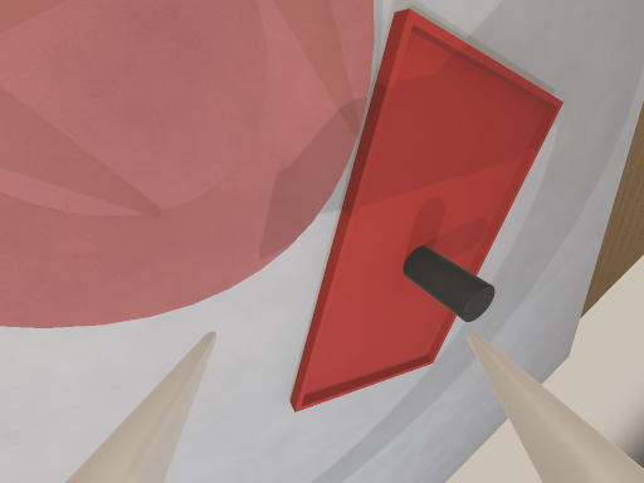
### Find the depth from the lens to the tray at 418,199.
about 217 mm

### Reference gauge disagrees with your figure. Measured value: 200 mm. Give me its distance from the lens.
200 mm

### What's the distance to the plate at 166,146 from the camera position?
about 114 mm

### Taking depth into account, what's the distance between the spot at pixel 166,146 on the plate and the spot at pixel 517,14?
about 212 mm

